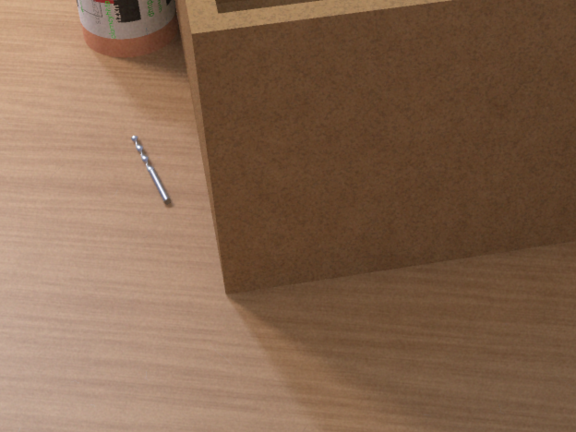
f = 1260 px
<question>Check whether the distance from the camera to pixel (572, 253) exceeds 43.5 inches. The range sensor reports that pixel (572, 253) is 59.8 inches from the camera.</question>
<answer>Yes.</answer>
